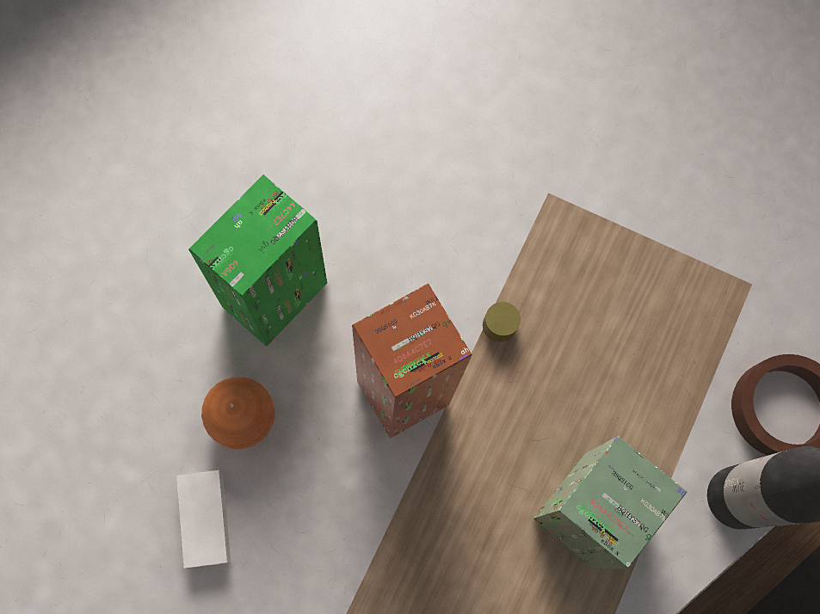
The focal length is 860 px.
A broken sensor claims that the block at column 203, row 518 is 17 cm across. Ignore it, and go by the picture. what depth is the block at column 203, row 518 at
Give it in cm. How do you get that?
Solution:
Physical size ~ 4.3 cm
Opposite edges: (180, 521), (226, 517)
Size in the image = sqrt((226 - 180)**2 + (521 - 517)**2) = 46 px
Depth = focal length * physical size / size in the image = 860 * 4.3 / 46 = 80.4 cm
